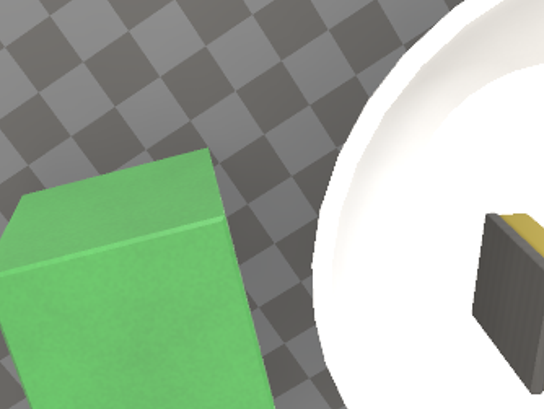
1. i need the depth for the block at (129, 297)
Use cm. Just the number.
10.9
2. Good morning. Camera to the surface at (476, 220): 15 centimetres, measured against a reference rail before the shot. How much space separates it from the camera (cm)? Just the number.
15
